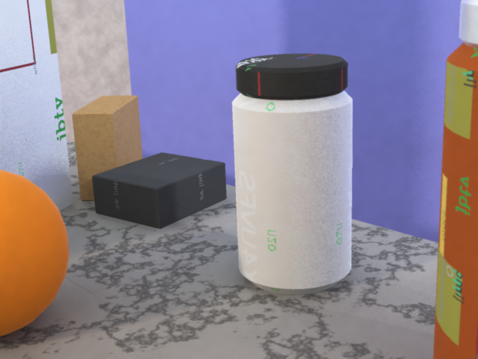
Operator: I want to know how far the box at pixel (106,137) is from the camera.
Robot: ~514 mm
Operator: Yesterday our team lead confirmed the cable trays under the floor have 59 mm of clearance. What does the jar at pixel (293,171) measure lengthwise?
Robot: ~121 mm
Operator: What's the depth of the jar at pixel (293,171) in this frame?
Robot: ~346 mm
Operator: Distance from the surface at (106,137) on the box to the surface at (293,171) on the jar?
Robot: ~207 mm
